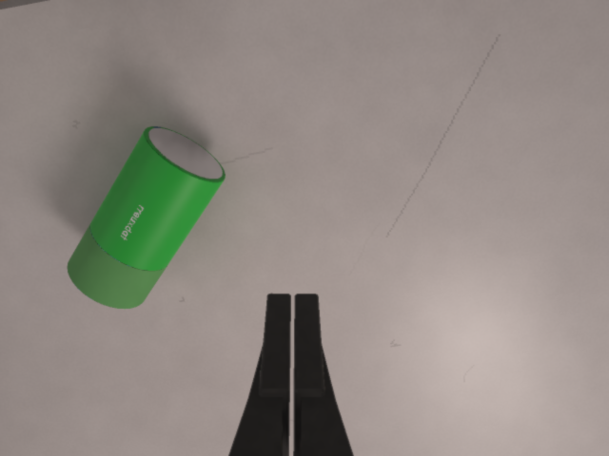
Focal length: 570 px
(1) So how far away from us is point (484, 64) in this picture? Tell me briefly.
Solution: Approximately 16.6 cm.
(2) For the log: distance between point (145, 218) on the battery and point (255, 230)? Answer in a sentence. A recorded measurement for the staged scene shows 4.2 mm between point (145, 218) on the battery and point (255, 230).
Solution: It looks closer to 4.2 cm, so I'd double-check that 4.2 mm.
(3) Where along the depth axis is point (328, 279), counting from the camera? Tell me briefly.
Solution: Maybe 19.6 cm.
